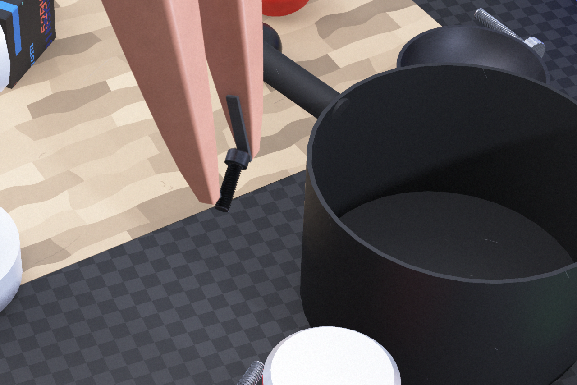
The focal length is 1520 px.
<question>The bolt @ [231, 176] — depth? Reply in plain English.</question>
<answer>Estimated at 59.2 centimetres.</answer>
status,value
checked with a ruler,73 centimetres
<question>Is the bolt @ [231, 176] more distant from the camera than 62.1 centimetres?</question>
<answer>yep</answer>
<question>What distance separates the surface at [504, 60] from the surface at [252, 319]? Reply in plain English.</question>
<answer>I get 39.8 centimetres.</answer>
